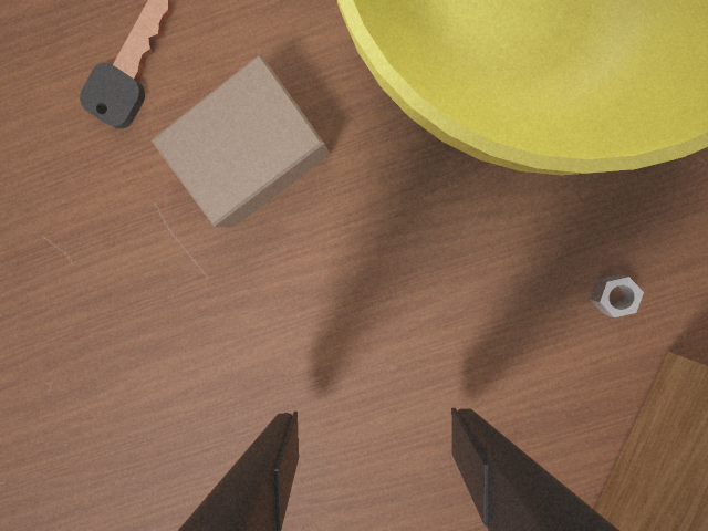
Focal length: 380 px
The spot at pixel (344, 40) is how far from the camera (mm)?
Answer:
134 mm.
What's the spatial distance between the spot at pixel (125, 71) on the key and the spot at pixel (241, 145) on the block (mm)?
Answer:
58 mm.
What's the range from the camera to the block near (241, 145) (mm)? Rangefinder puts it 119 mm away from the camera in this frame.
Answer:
119 mm.
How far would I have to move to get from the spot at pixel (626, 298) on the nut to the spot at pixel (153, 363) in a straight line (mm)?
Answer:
175 mm.
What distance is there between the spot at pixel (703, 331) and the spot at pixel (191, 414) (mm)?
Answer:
190 mm.
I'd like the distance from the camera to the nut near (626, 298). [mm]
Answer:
134 mm.
